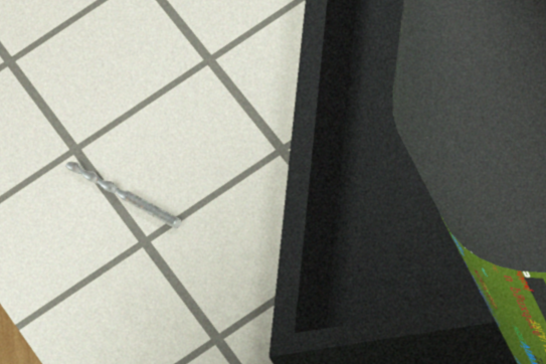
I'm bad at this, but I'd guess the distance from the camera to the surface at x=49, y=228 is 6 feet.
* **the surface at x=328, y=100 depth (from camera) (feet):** 5
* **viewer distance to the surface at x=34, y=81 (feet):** 5
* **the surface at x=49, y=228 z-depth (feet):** 5
